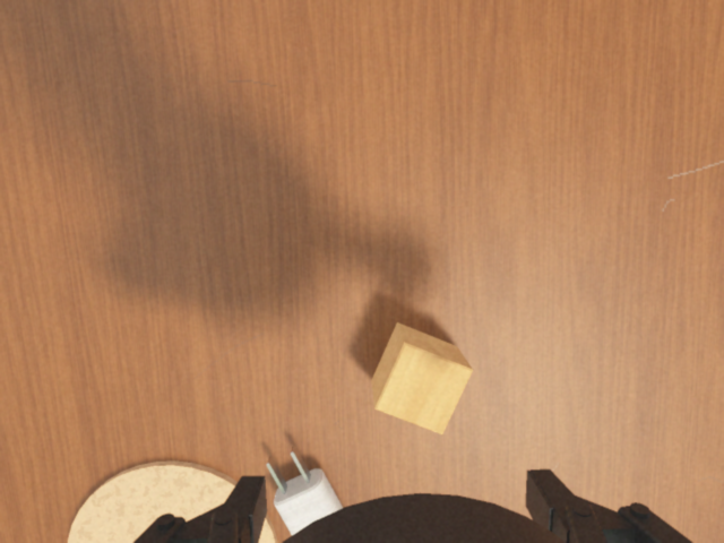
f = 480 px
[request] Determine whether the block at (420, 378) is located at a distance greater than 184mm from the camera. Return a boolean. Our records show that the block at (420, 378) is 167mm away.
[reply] False
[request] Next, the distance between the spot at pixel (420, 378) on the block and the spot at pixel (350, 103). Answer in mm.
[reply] 103mm
